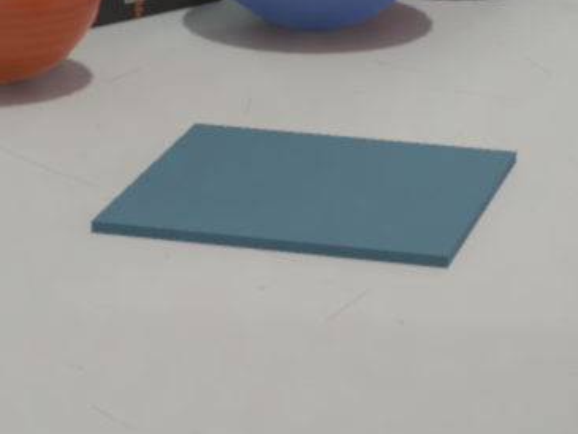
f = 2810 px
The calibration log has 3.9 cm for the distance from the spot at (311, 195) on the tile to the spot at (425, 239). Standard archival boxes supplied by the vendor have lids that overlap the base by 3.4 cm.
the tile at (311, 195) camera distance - 64.1 cm
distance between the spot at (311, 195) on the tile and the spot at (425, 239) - 3.9 cm
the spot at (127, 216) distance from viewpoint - 62.5 cm
